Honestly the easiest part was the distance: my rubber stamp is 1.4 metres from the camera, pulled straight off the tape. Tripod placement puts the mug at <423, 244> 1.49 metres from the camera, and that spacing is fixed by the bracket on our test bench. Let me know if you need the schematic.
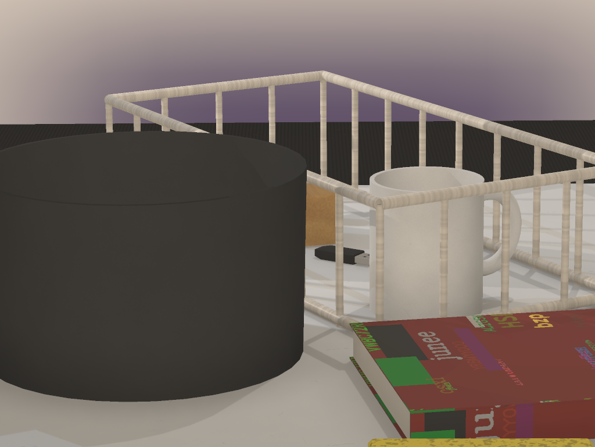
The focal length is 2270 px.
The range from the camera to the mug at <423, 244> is 1.49 metres.
